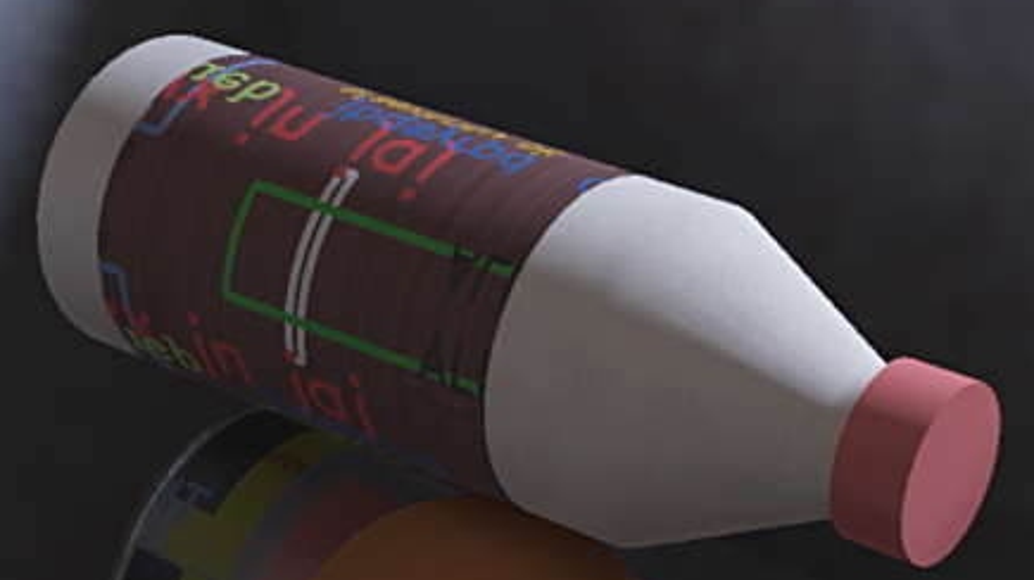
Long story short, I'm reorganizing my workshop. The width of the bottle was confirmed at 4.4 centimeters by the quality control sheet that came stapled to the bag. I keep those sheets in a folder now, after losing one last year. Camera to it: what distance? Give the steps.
Physical span ≈ 4.4 cm (as stated)
Edges: (455, 480), (581, 157)
Span in the image = √((581 - 455)² + (480 - 157)²) = 347 px
Focal length ≈ 2490 px
Depth = focal length · physical span / span in the image = 2490 · 4.4 / 347 = 31.6 cm
